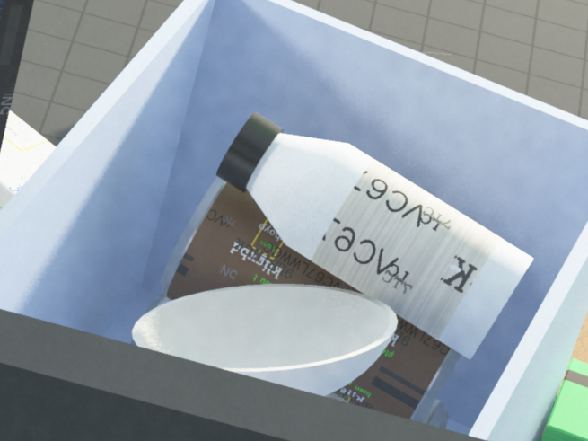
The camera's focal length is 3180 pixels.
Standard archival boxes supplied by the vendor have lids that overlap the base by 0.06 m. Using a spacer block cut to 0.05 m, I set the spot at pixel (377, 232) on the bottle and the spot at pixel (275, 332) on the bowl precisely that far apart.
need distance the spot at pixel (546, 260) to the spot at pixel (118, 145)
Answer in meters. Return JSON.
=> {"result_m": 0.15}
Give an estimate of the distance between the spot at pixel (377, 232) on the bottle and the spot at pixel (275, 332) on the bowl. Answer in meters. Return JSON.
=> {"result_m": 0.05}
